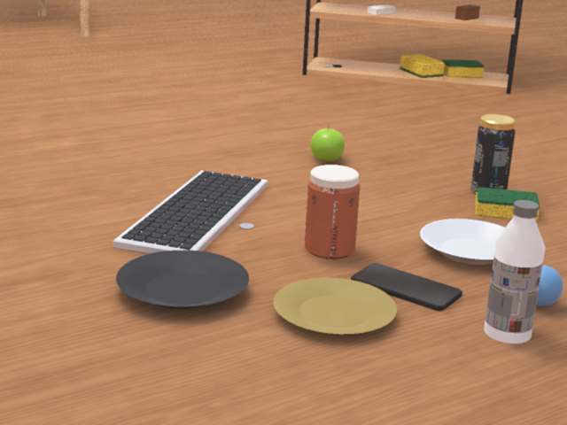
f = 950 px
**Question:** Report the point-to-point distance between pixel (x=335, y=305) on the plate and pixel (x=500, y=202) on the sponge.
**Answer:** That's roughly 47.4 centimetres.

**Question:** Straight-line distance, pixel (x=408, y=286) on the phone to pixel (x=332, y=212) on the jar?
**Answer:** 16.1 centimetres or so.

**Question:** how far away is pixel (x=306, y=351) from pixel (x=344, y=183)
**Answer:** About 31.2 centimetres apart.

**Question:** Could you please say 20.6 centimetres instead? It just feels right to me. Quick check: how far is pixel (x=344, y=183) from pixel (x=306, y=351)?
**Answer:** My estimate is 31.2 centimetres.

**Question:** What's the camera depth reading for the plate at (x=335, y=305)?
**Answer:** Its depth is about 128.3 centimetres.

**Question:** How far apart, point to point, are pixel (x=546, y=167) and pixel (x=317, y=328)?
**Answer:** Around 88.5 centimetres, point to point.

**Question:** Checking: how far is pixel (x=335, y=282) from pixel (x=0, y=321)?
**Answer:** approx 45.2 centimetres

